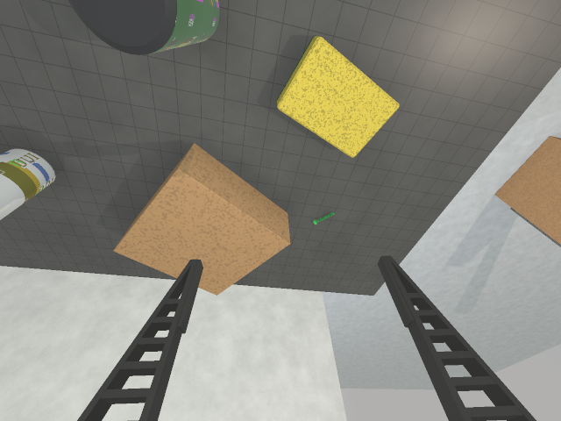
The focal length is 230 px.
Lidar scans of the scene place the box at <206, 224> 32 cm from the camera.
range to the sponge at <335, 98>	26.3 cm
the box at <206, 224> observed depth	32 cm
